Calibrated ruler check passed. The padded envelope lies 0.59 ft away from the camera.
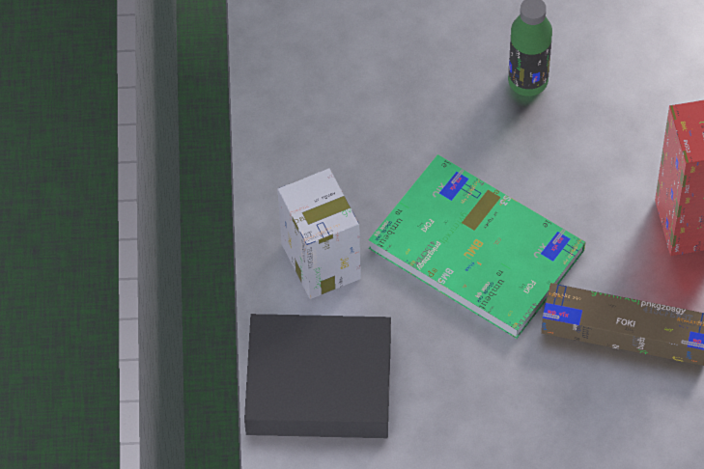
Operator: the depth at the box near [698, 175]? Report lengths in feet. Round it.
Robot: 10 ft
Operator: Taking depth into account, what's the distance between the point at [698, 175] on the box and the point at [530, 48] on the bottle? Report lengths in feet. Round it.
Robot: 1 ft
